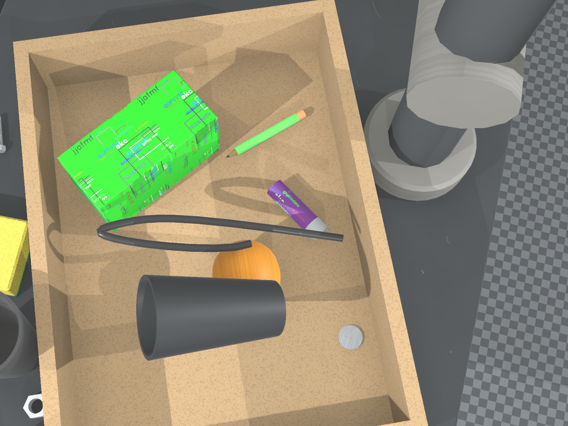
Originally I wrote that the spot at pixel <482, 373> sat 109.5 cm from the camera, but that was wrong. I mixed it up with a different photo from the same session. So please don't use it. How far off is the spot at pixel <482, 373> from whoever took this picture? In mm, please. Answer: About 1358 mm
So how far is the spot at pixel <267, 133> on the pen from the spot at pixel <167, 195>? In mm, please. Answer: About 114 mm
